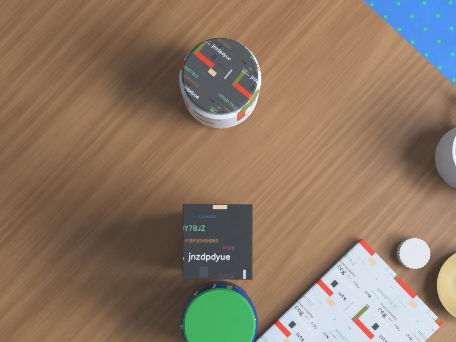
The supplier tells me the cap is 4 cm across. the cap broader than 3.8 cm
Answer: yes
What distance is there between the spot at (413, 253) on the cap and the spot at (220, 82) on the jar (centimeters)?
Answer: roughly 32.3 cm
